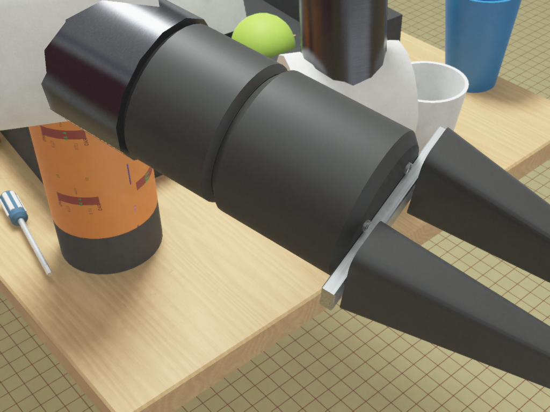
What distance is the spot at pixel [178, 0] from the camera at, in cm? 89.1
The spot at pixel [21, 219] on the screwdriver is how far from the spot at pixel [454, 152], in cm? 48.5
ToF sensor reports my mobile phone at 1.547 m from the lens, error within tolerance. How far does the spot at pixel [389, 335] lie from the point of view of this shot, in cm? 155.9
